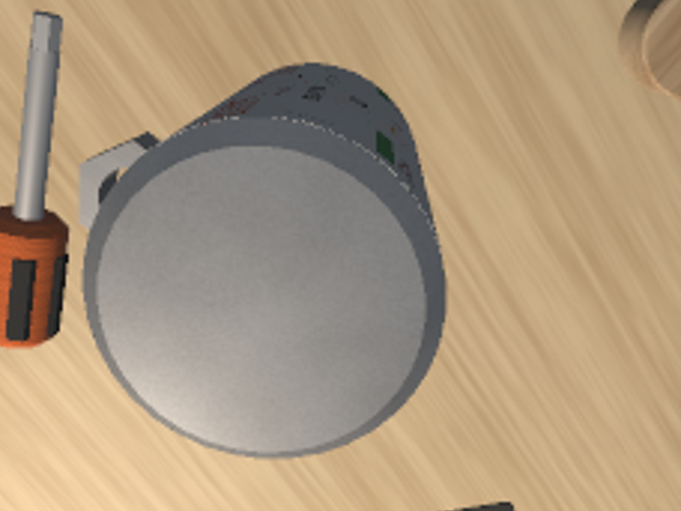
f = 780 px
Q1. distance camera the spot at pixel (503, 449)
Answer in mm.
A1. 282

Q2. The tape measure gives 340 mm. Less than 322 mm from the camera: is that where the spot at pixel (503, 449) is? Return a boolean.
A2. False

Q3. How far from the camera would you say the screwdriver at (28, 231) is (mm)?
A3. 289

